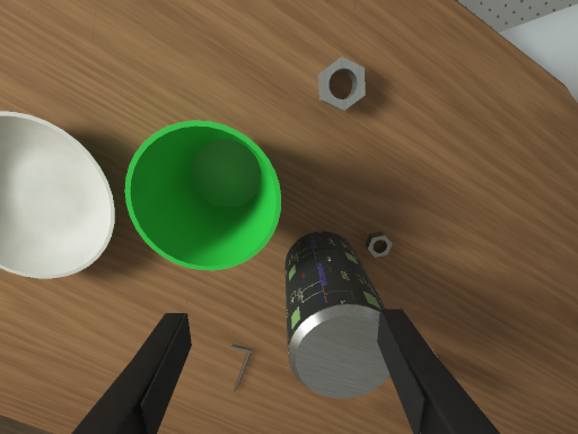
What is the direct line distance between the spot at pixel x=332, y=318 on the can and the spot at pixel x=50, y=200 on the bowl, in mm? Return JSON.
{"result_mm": 253}
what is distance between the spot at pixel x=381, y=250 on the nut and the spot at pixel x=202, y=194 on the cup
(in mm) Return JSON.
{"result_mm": 165}
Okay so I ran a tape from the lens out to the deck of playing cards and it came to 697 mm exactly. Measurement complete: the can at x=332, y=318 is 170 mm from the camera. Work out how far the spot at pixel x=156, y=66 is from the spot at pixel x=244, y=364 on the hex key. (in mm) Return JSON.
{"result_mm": 280}
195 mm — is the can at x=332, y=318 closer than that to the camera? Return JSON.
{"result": true}
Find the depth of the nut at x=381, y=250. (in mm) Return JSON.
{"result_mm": 284}
